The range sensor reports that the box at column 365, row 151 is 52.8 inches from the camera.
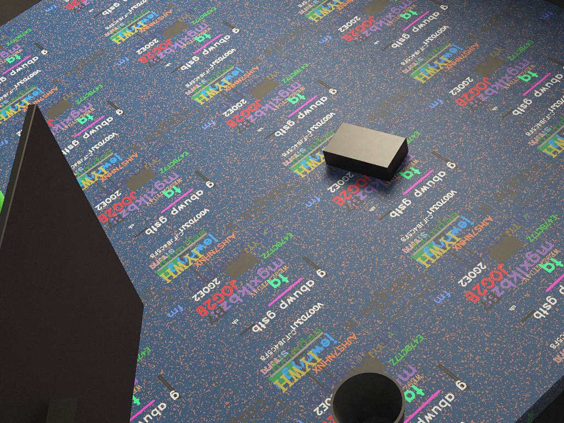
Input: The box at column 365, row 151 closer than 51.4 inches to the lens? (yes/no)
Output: No
